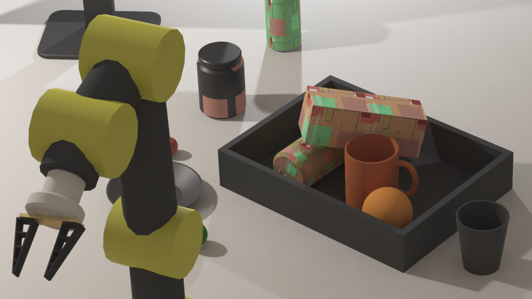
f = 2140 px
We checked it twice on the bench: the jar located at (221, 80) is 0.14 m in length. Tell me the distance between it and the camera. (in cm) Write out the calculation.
Actual size ≈ 14.0 cm, as given
Opposite edges: (218, 41), (224, 118)
Size in the image = √((224 - 218)² + (118 - 41)²) = 77 px
Depth = focal length · actual size / size in the image = 2140 · 14.0 / 77 = 389.1 cm
